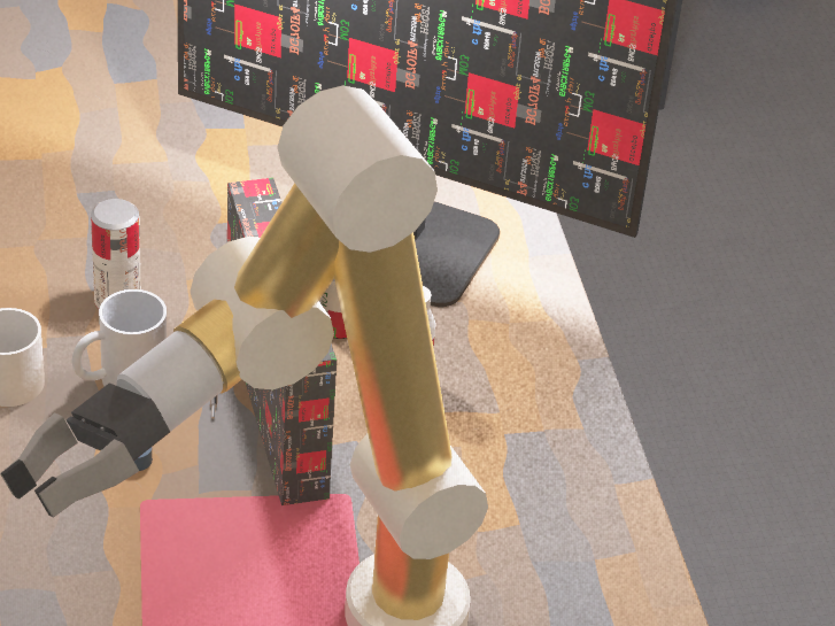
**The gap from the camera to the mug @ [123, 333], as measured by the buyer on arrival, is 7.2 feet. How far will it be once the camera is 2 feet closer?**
5.2 feet

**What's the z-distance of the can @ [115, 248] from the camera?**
7.5 feet

